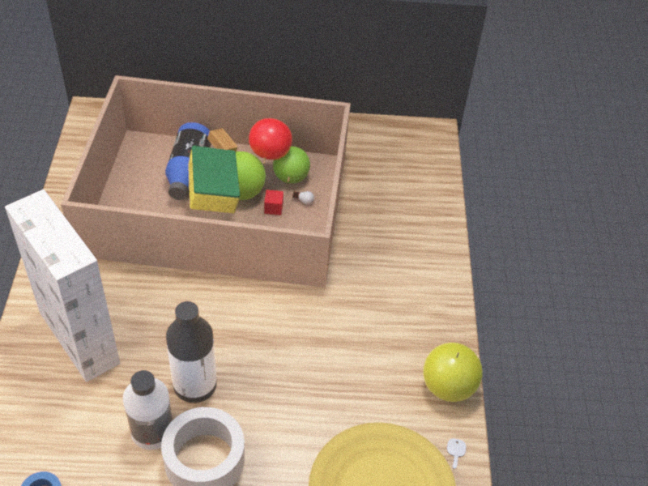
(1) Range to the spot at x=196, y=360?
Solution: Somewhere near 46.3 in.
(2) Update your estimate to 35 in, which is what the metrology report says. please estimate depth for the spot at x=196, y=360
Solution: That's 35 in.
